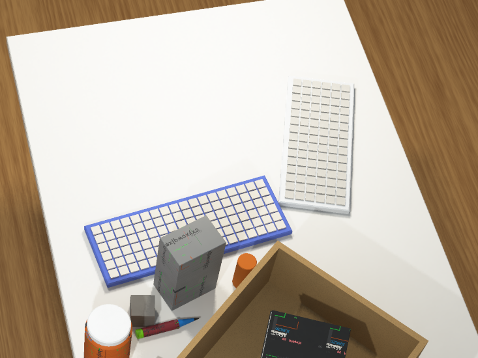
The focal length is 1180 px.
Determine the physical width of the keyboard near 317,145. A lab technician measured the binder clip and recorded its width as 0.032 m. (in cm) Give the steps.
Depth ≈ 224.6 cm
Endpoints: (283, 142), (351, 147)
Size in pixels = √((351 - 283)² + (147 - 142)²) = 68 px
Real size = depth · size in pixels / focal length = 224.6 · 68 / 1180 = 12.9 cm
